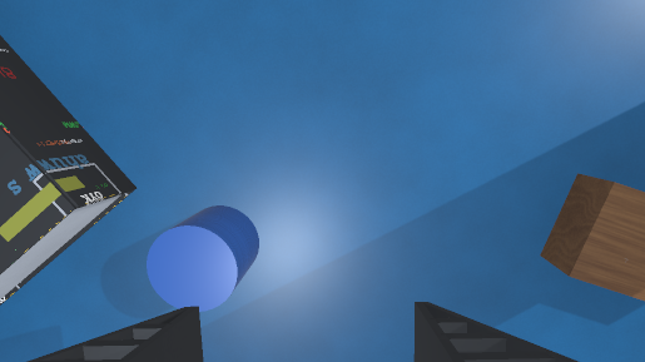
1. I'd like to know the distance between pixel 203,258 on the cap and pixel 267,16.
4 inches
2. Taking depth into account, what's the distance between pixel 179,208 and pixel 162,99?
2 inches
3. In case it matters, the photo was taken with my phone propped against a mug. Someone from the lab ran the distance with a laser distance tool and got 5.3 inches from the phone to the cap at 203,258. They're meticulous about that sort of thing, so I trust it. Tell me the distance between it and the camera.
5.3 inches
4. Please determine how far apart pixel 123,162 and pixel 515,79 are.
7.1 inches
